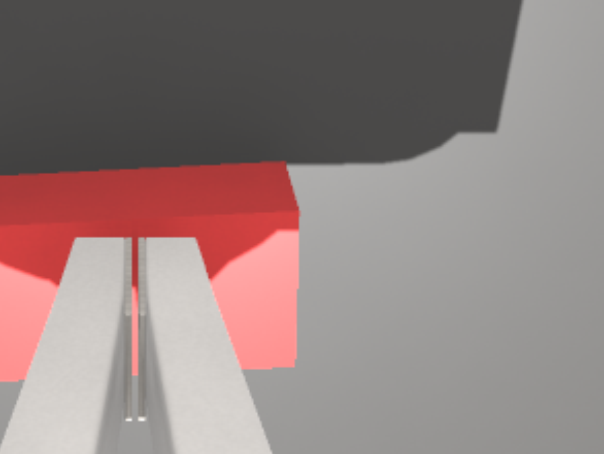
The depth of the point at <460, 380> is 9 inches.
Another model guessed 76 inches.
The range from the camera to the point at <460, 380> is 9 inches.
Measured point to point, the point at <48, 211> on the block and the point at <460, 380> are 4 inches apart.
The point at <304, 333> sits 8 inches from the camera.
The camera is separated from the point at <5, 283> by 7 inches.
